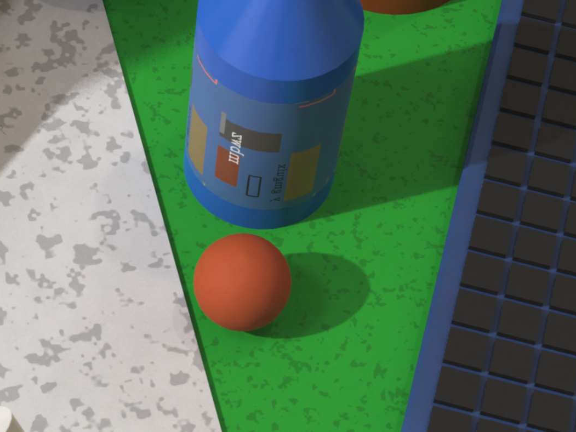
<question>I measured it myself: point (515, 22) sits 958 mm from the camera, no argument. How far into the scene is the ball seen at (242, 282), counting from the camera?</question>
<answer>832 mm.</answer>
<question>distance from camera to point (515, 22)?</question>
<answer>958 mm.</answer>
